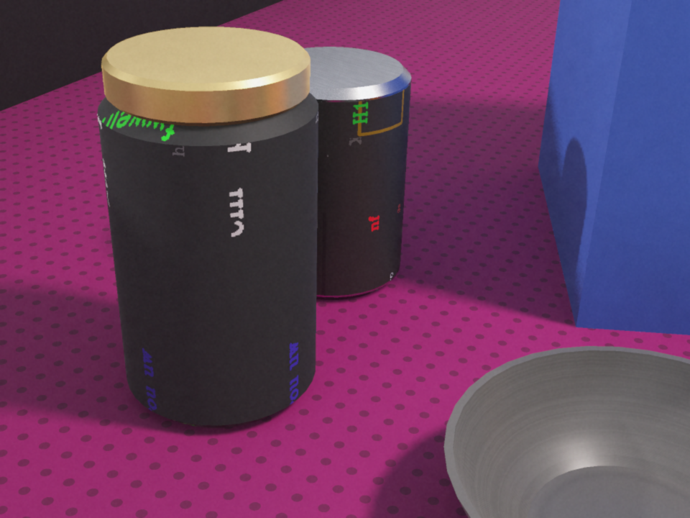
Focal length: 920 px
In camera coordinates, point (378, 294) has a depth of 46.9 centimeters.
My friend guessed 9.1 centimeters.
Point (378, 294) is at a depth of 46.9 centimeters.
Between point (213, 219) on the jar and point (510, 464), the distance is 14.1 centimeters.
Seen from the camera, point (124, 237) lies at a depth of 34 centimeters.
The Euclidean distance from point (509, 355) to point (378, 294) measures 7.8 centimeters.
